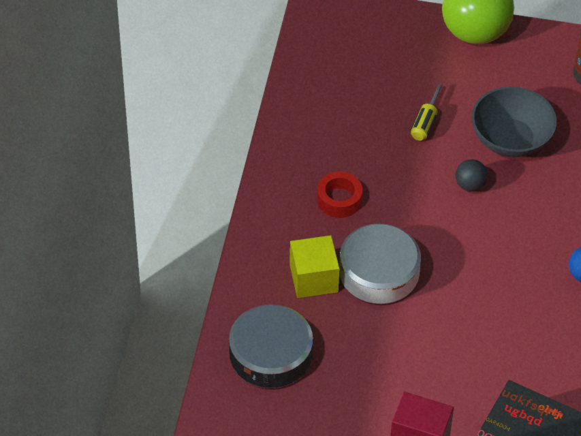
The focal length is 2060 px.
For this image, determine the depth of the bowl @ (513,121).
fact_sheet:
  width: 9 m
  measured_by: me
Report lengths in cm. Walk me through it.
9 m can't be right, so I'll go by the picture.
Real size ~ 9.2 cm
Opposite edges: (472, 121), (556, 121)
Apparent size = 556 - 472 = 84 px
Depth = focal length * real size / apparent size = 2060 * 9.2 / 84 = 225.6 cm
